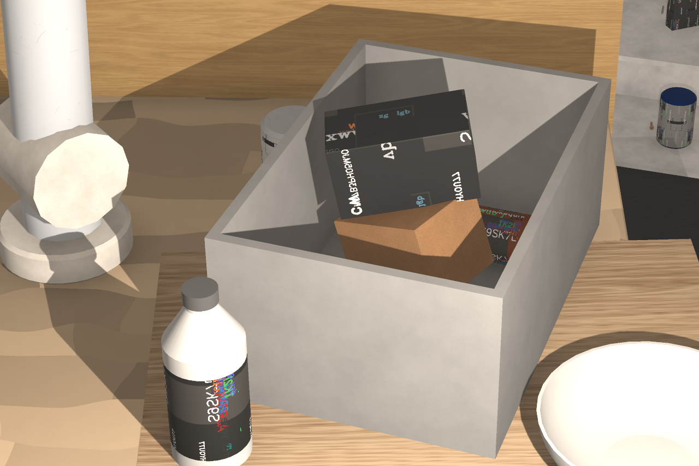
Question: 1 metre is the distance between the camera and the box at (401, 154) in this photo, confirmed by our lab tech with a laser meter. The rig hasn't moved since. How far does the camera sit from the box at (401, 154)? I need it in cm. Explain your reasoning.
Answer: Distance from the camera = 100.0 cm (from the question)
There's nothing to calculate: the depth is 100.0 cm.
